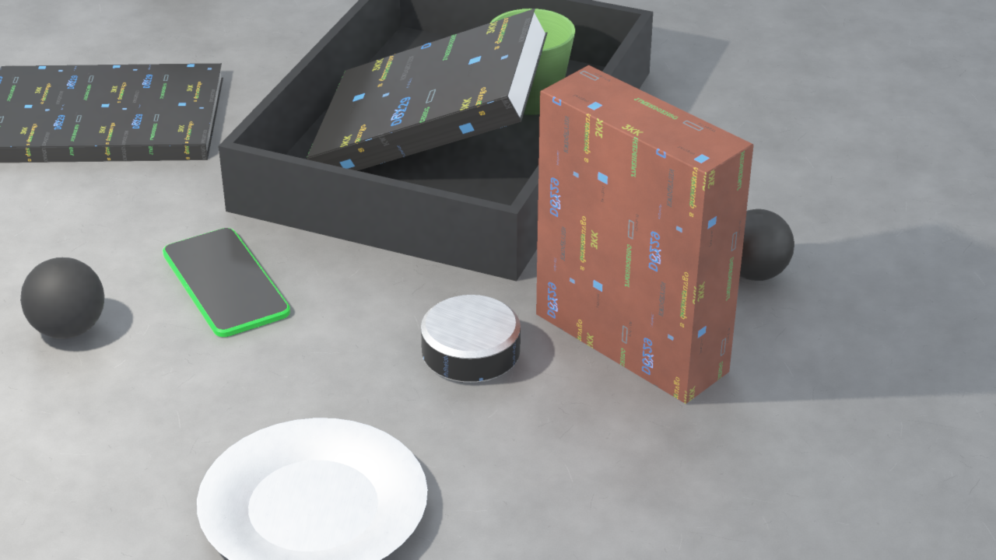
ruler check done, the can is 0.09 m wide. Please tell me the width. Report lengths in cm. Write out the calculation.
Real size = 9.0 cm, as given
Answer: 9.0 cm
